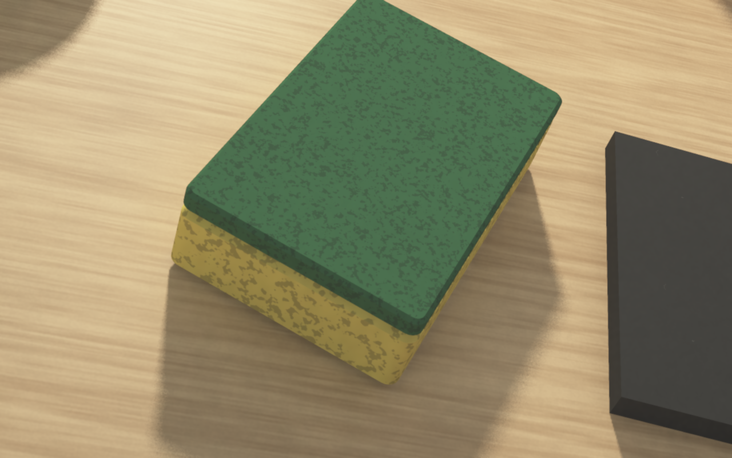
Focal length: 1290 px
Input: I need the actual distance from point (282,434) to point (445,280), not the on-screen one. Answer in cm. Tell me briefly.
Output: That's roughly 5.1 centimetres.
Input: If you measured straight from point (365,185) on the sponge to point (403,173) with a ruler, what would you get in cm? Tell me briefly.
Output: ~1.1 centimetres
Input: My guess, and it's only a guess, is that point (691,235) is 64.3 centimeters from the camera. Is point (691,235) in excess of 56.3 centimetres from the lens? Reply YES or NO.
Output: NO.
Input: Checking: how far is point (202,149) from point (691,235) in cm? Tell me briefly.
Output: About 13.5 centimetres.
